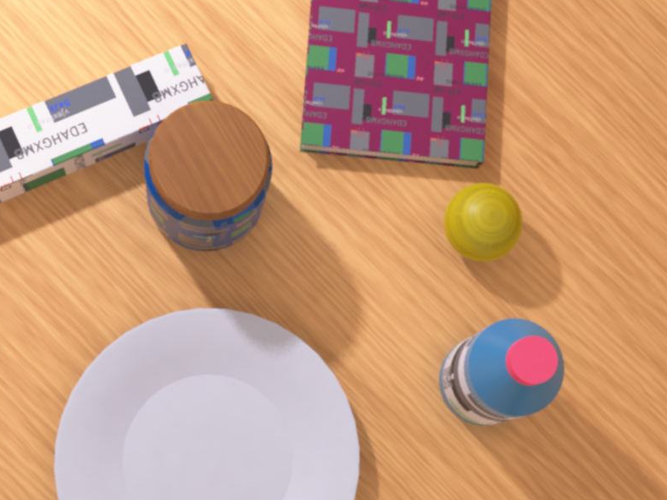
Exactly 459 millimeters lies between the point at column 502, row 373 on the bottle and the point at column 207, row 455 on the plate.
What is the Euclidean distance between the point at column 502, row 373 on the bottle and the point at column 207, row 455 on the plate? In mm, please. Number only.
459
